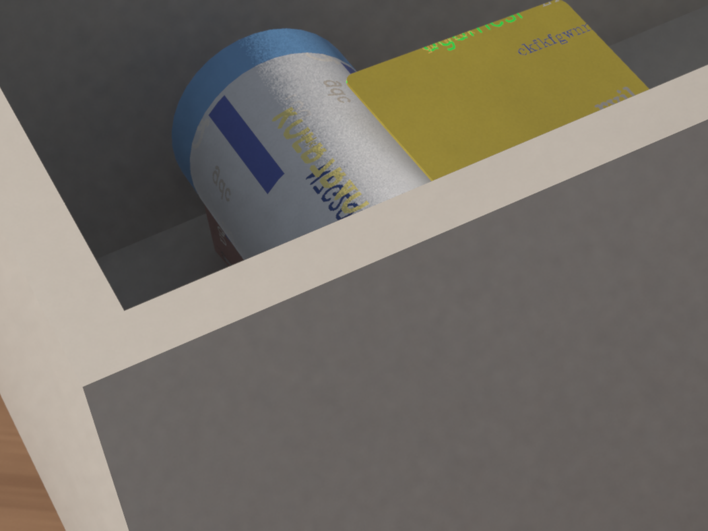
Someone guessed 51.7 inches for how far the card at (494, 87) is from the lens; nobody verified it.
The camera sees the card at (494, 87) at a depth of 25.3 inches.
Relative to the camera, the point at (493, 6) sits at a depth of 29.8 inches.
